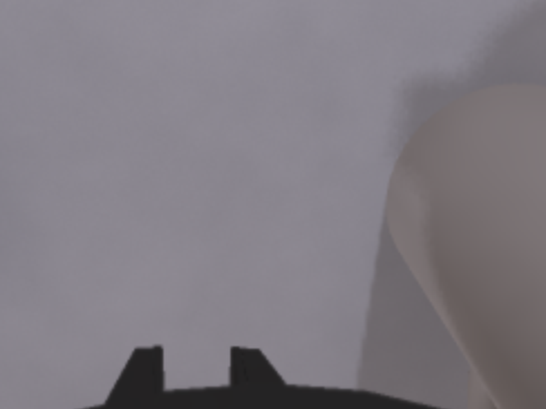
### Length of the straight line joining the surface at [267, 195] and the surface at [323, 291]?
Just about 39 millimeters.

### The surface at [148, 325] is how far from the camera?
Approximately 304 millimeters.

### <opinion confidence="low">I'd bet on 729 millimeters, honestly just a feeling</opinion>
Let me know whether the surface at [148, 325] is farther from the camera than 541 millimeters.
Nope.

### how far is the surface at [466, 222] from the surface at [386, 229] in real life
About 56 millimeters apart.

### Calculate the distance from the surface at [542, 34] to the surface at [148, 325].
Close to 143 millimeters.

